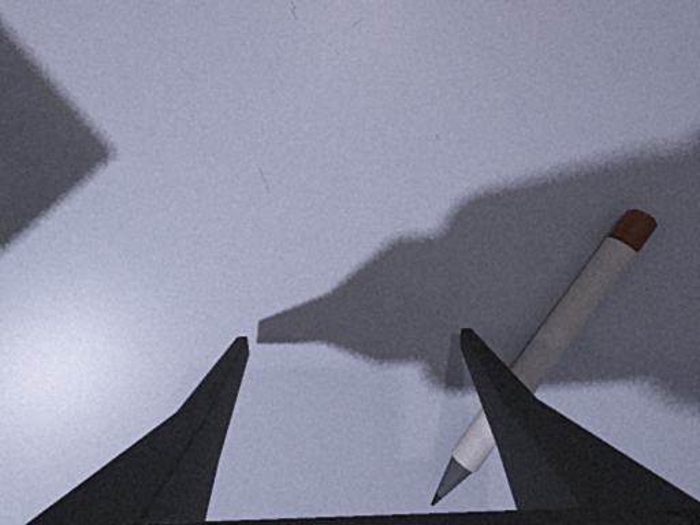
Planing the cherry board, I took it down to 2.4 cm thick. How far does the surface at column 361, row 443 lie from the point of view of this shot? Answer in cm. 15.6
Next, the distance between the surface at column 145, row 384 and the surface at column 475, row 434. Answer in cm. 10.1
